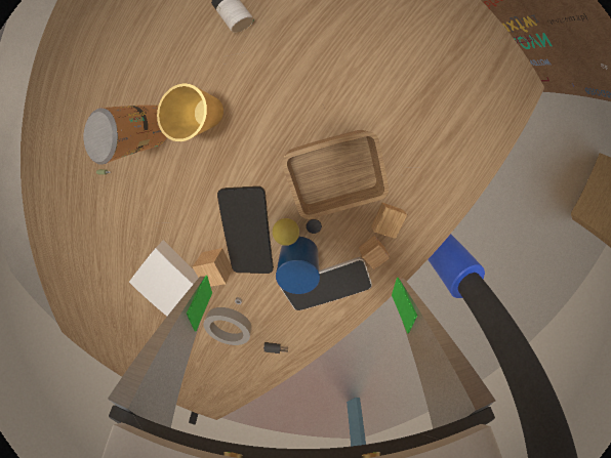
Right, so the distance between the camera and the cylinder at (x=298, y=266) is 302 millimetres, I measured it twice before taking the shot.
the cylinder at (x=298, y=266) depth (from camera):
302 millimetres
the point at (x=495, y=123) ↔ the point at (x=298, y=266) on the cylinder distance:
394 millimetres
